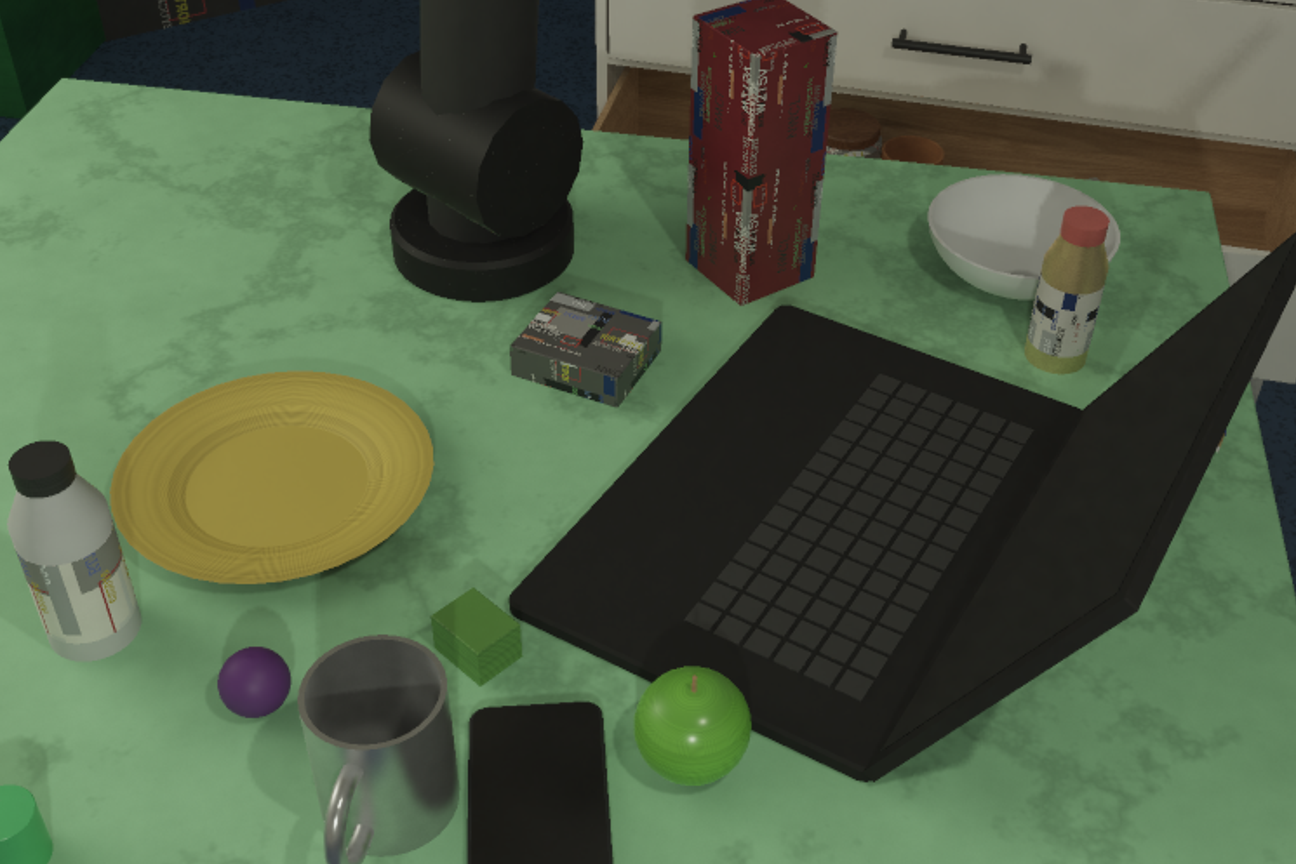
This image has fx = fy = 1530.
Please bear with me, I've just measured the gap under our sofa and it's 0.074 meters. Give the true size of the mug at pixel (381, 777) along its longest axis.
0.107 meters
